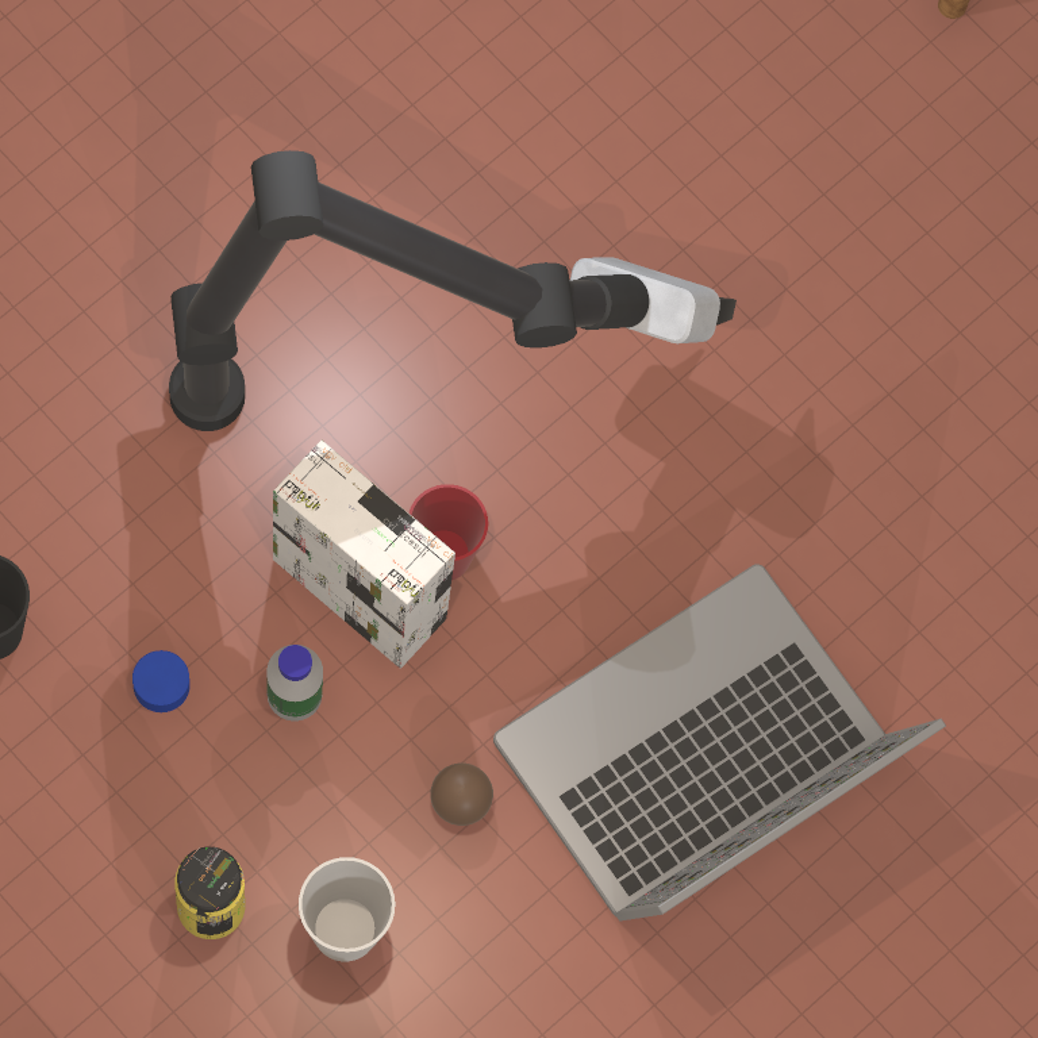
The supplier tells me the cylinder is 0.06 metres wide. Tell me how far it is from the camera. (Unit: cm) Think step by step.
Physical size = 6.0 cm (as stated)
Endpoints: (133, 681), (188, 681)
Size in pixels = 188 - 133 = 55 px
Focal length ≈ 4260 px
Distance = focal length × physical size / size in pixels = 4260 × 6.0 / 55 = 464.7 cm
